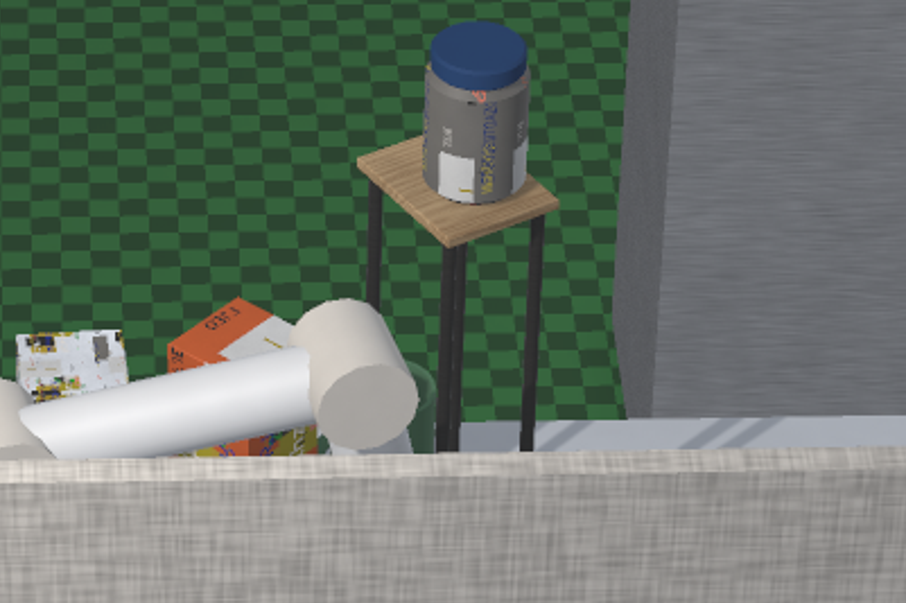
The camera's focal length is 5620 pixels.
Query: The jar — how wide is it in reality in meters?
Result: 0.06
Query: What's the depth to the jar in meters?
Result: 3.44
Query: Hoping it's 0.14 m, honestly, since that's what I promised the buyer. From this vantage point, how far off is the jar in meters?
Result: 3.44
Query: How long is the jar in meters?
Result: 0.11
